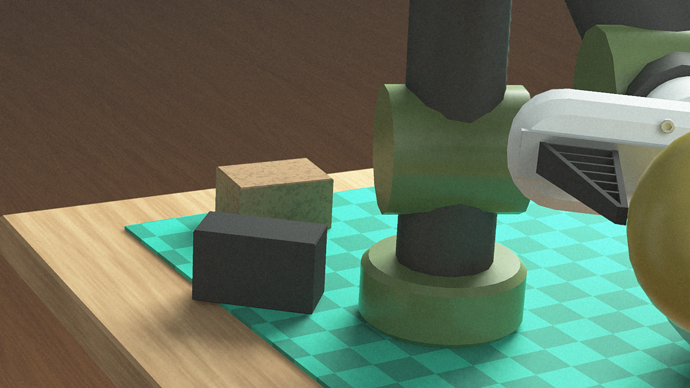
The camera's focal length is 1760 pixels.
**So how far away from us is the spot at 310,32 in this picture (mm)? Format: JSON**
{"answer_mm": 4714}

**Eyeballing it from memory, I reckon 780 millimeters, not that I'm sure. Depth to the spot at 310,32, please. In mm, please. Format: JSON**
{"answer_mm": 4714}

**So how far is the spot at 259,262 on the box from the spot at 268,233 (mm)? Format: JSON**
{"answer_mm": 17}

